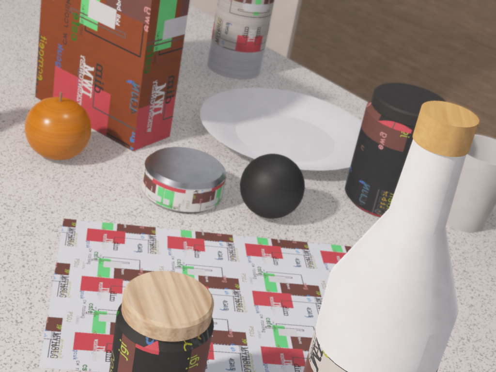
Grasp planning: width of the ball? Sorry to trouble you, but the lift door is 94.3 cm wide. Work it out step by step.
Distance from the camera: about 89.3 cm
Endpoints: (245, 204), (298, 168)
Size in pixels = sqrt((298 - 245)^2 + (204 - 168)^2) = 64 px
Focal length: about 890 px
Physical size = distance from the camera * size in pixels / focal length = 89.3 * 64 / 890 = 6.4 cm
